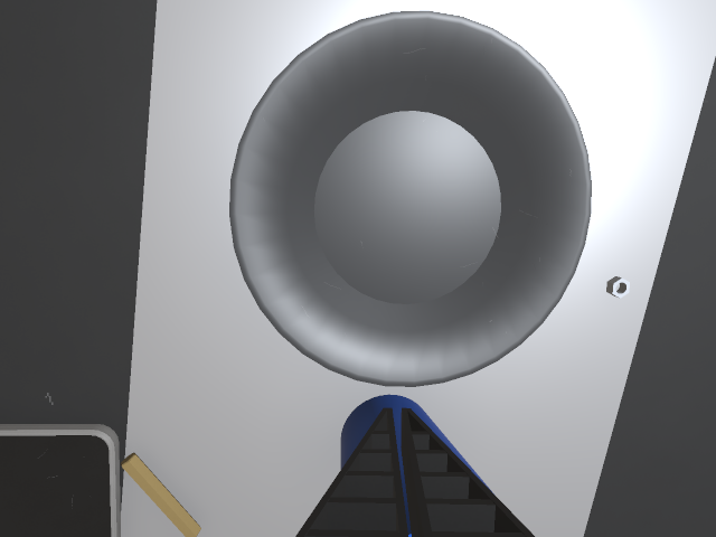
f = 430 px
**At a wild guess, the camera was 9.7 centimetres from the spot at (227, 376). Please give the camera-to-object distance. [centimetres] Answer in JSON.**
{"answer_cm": 21.3}

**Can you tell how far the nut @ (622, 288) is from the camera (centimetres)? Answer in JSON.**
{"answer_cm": 23.2}

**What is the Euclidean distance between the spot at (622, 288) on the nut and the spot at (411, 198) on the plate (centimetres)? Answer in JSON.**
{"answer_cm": 12.7}

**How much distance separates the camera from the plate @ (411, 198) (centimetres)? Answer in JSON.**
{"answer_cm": 20.5}

